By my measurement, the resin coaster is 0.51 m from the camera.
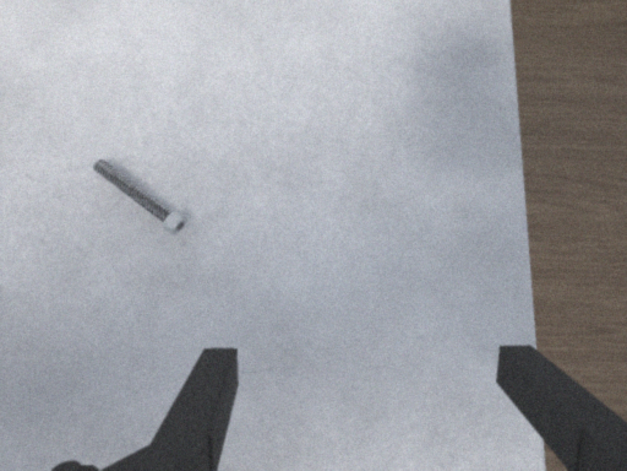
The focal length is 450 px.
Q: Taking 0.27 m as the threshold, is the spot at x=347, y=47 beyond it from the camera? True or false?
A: False
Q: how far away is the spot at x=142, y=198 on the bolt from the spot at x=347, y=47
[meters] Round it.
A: The distance is about 0.11 m.
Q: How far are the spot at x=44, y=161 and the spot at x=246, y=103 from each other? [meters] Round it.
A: Roughly 0.09 m in a straight line.
